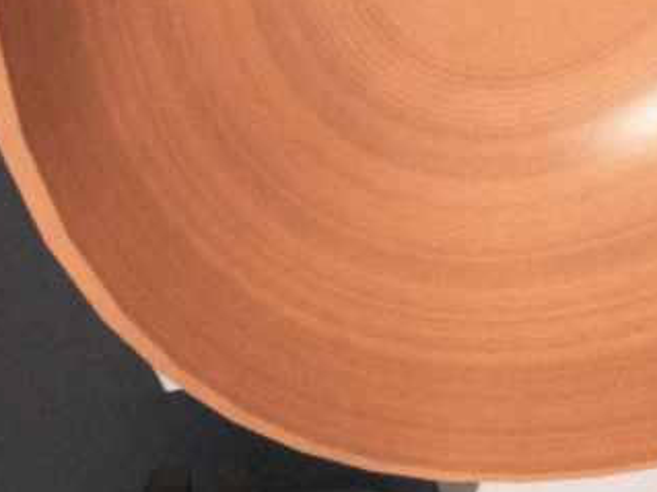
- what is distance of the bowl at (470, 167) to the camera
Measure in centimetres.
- 16.4 cm
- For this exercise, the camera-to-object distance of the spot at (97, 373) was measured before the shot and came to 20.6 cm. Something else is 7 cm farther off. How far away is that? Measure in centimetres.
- 27.6 cm
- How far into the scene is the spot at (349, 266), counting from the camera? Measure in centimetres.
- 14.9 cm
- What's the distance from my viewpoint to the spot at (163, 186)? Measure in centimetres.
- 11.6 cm
